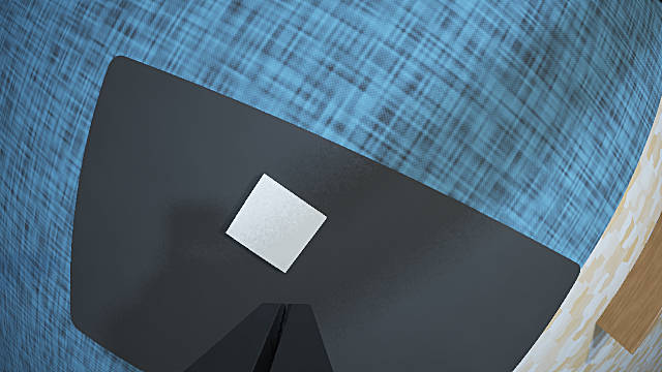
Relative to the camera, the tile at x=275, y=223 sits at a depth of 20.8 centimetres.
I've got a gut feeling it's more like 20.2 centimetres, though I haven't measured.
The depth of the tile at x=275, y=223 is 20.8 centimetres.
